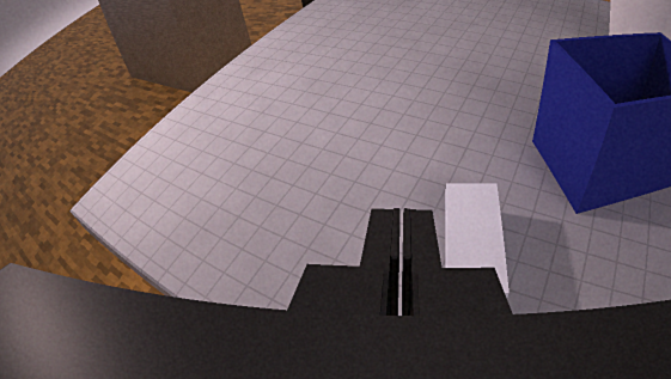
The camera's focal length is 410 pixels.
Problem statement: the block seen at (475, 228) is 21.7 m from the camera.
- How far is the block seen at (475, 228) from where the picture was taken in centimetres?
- That 21.7 m doesn't fit this picture. I'd estimate 21.7 cm.
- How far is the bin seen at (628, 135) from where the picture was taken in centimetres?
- I'd say 18.9 cm.
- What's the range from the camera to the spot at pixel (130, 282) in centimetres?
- About 120.1 cm.
